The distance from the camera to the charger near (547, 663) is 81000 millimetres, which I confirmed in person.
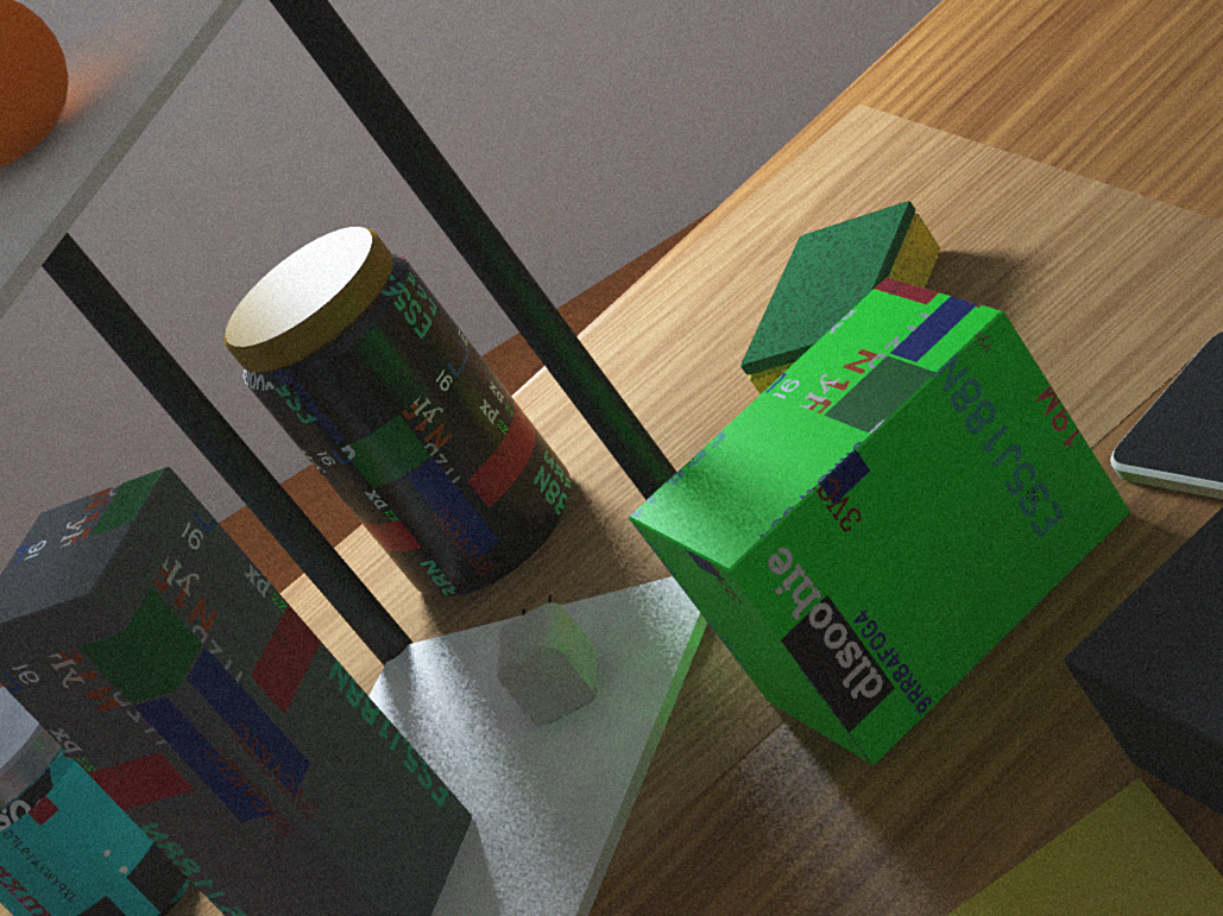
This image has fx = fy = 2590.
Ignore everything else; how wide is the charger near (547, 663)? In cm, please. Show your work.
81000 millimetres can't be right, so I'll go by the picture.
Distance ≈ 101.6 cm
Edge pixels: (509, 693), (584, 633)
Size in pixels = √((584 − 509)² + (693 − 633)²) = 96 px
Actual size = distance × size in pixels ÷ focal length = 101.6 × 96 ÷ 2590 = 3.8 cm
